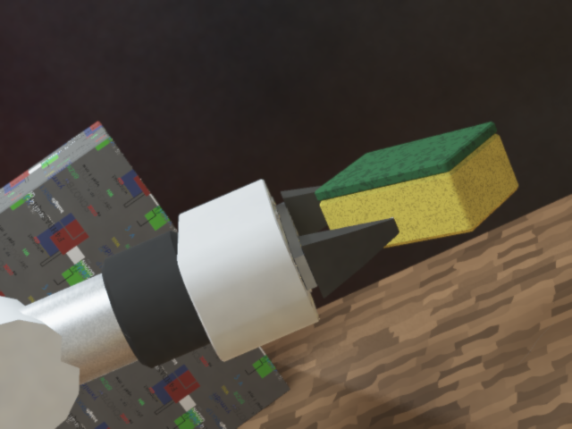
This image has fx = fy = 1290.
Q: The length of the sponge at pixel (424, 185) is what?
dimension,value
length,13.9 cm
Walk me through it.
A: True size: about 13.9 cm (from the question)
There's nothing to calculate: the length is 13.9 cm.
